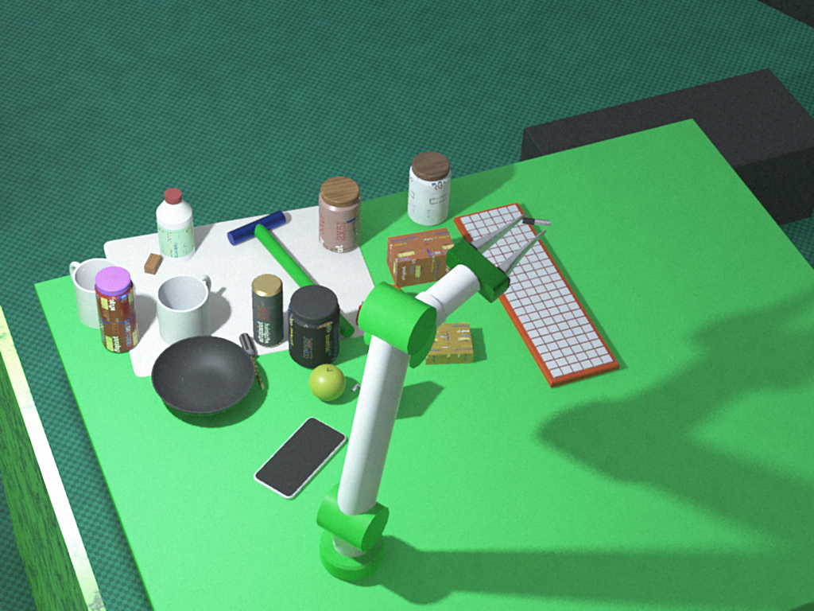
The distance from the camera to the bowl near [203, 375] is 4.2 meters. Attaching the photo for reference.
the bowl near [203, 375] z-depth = 4.2 meters
